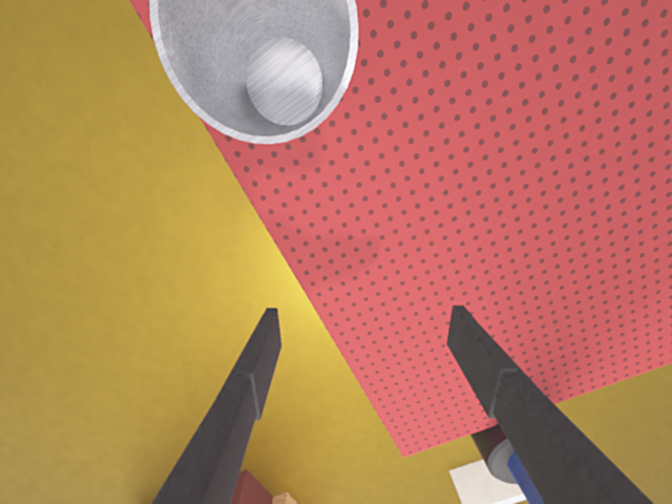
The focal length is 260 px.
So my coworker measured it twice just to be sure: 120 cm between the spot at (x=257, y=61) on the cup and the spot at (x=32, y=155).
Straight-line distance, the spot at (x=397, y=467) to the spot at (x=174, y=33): 192 cm.
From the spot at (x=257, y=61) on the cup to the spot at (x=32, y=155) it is 120 cm.
